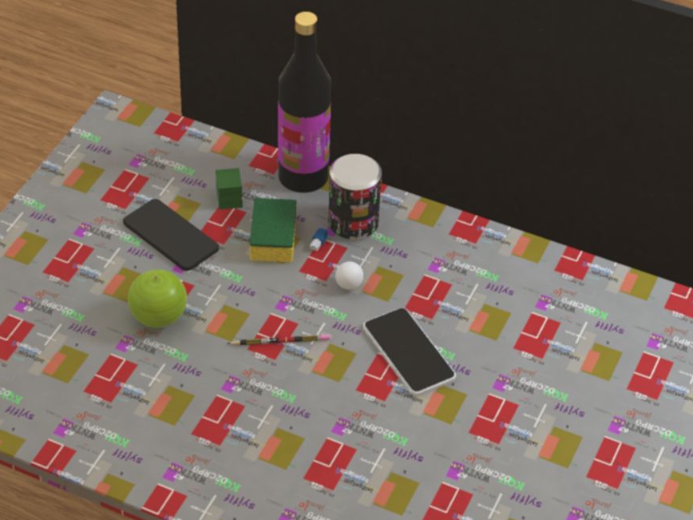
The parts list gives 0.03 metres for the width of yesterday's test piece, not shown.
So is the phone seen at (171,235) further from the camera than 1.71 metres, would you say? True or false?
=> True.
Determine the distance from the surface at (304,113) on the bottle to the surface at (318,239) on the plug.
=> 0.18 metres.
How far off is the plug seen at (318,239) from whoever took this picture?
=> 2.62 metres.
